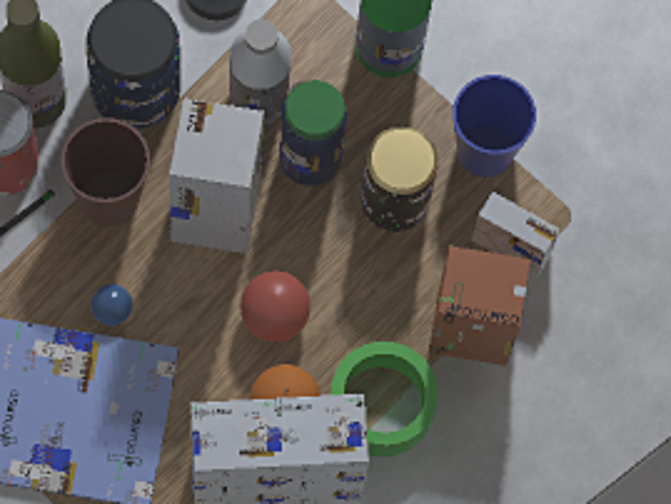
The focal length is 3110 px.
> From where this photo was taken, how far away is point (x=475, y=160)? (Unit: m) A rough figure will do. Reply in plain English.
The z-distance from the camera to point (x=475, y=160) is 3 m.
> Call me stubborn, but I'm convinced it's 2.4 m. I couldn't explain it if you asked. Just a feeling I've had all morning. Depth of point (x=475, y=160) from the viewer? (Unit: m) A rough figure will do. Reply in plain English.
Seen from the camera, point (x=475, y=160) lies at a depth of 3 m.
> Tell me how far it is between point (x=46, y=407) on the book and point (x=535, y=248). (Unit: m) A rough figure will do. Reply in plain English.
From point (x=46, y=407) on the book to point (x=535, y=248) it is 0.5 m.
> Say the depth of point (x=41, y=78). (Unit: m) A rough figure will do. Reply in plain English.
The camera is separated from point (x=41, y=78) by 2.9 m.
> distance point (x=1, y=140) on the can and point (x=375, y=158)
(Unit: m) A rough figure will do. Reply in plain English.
The direct distance between point (x=1, y=140) on the can and point (x=375, y=158) works out to 0.3 m.
